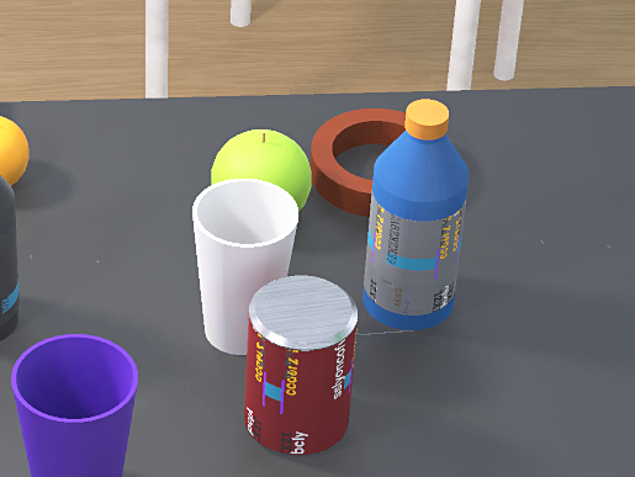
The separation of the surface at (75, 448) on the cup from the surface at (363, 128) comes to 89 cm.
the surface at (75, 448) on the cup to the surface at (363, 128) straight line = 89 cm
